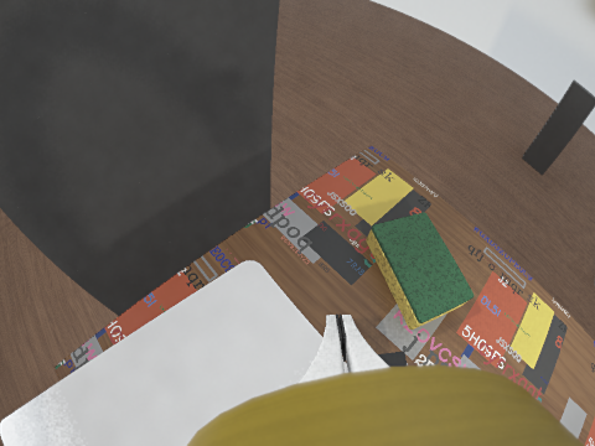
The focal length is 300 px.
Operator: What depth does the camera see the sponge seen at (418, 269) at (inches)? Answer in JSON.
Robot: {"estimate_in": 10.9}
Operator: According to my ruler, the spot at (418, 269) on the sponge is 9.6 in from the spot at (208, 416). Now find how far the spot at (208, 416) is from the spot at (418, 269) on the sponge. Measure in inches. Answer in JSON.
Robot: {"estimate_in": 9.6}
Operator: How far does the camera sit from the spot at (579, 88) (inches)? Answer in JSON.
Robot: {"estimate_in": 42.9}
